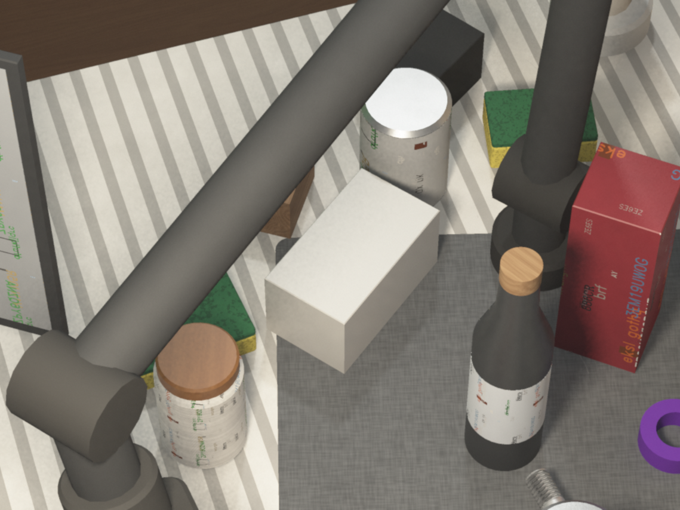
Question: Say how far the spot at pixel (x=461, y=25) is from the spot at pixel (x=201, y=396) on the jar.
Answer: 0.45 meters

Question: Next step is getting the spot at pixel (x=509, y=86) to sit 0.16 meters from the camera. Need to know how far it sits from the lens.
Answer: 2.01 meters

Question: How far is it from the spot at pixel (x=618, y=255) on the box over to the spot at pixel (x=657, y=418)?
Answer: 0.15 meters

